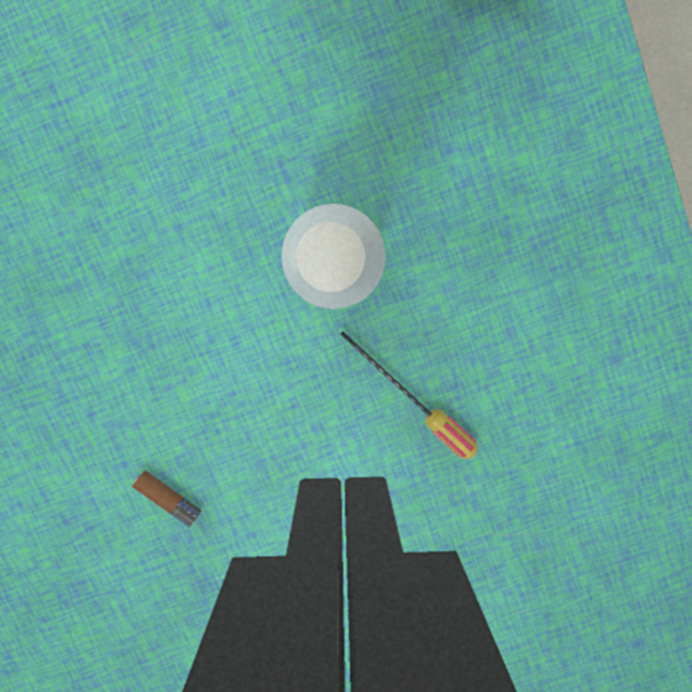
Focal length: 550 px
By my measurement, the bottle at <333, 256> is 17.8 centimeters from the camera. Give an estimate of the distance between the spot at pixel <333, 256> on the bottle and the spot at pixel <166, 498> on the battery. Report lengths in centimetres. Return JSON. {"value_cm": 18}
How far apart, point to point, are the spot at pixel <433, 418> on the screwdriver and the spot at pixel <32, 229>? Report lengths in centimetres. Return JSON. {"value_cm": 22.5}
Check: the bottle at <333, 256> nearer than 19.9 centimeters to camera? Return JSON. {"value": true}
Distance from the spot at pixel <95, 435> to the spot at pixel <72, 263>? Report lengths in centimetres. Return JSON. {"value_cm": 9.1}
